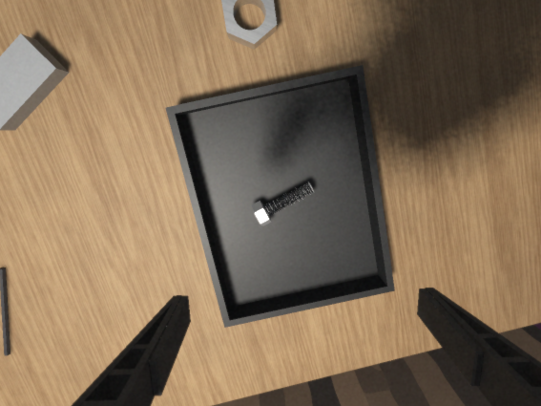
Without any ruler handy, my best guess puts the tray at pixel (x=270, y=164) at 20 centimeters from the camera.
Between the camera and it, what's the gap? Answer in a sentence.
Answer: The camera is separated from the tray at pixel (x=270, y=164) by 25.4 centimeters.
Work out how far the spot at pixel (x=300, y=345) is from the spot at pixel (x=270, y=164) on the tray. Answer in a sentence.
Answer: Between the spot at pixel (x=270, y=164) on the tray and the spot at pixel (x=300, y=345), the distance is 15.2 centimeters.
